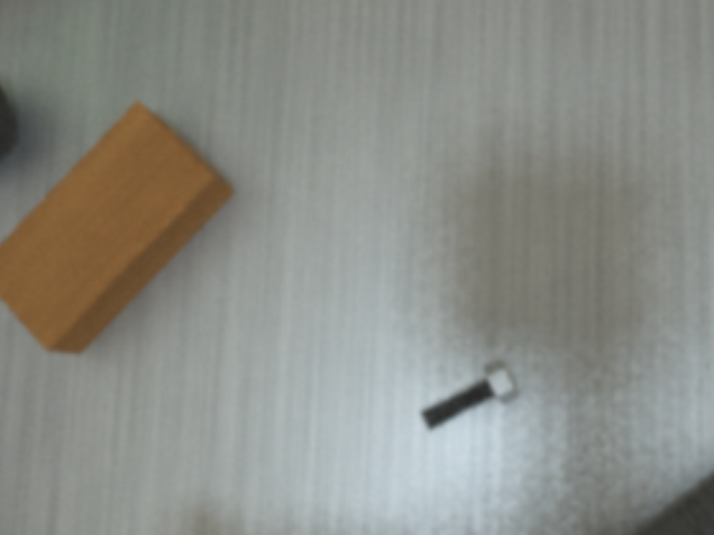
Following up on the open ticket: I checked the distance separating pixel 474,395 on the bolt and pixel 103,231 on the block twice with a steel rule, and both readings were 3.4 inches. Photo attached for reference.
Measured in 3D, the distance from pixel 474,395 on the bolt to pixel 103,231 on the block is 3.4 inches.
